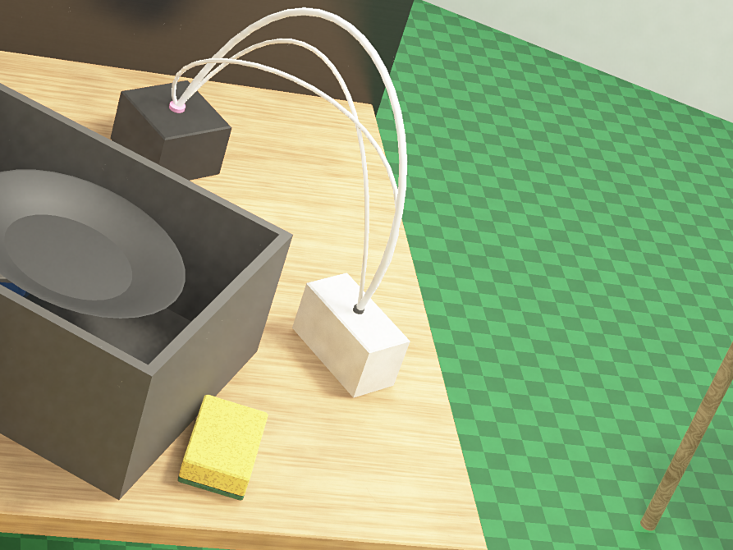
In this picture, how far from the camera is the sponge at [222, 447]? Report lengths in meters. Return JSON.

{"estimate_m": 1.91}

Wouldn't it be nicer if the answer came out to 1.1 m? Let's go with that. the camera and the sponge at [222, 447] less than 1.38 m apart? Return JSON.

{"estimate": false}

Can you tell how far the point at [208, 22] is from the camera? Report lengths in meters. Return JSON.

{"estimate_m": 2.44}

